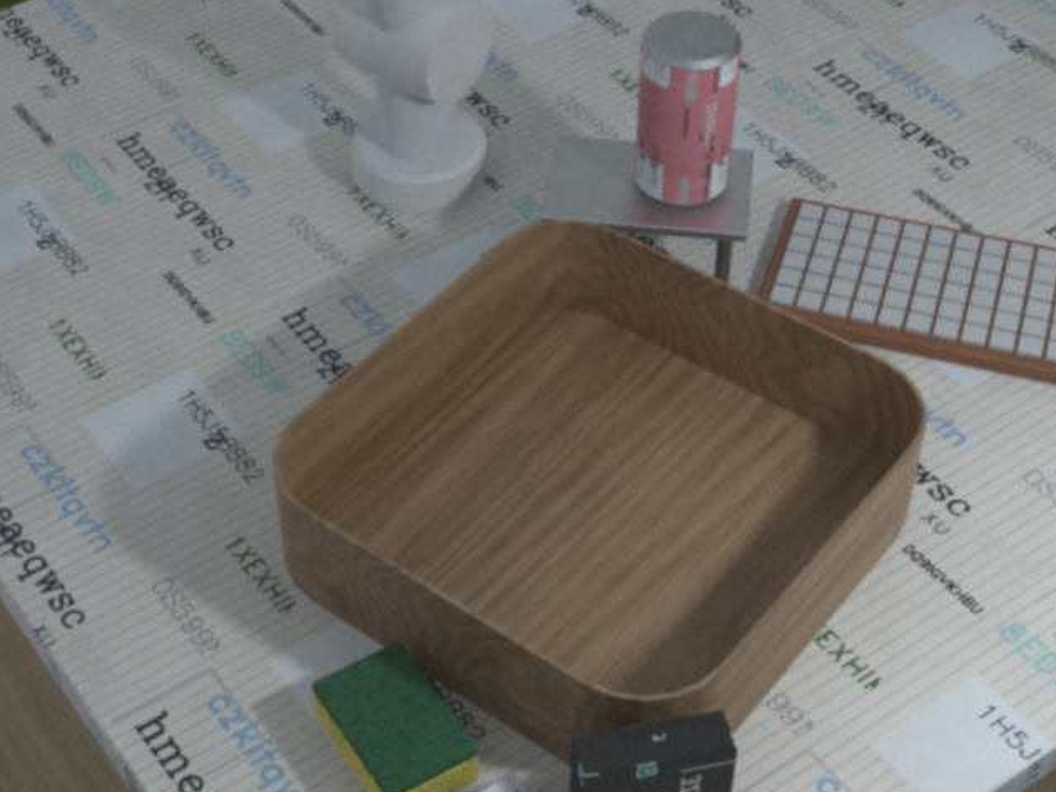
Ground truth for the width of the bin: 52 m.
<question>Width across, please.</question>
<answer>Roughly 0.33 m. The 52 m figure must have the wrong number or unit.</answer>
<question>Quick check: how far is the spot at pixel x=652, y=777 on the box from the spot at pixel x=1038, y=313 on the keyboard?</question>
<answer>0.501 m.</answer>
